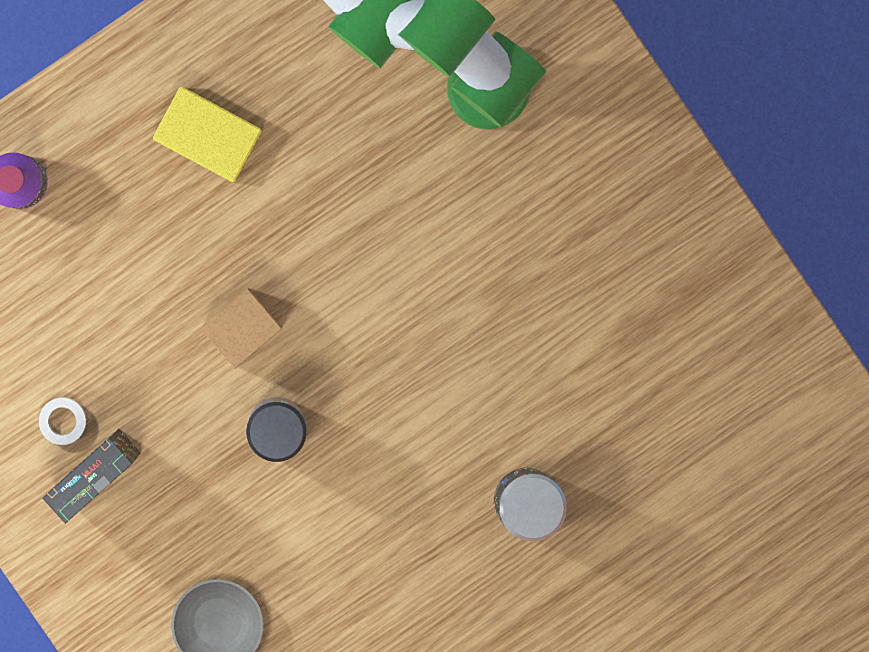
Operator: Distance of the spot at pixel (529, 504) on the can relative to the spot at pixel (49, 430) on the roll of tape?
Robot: 0.55 m
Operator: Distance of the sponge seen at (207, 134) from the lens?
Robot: 3.55 m
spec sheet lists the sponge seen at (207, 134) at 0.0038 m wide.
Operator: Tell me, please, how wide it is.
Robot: That 0.0038 m doesn't fit this picture. I'd estimate 0.07 m.
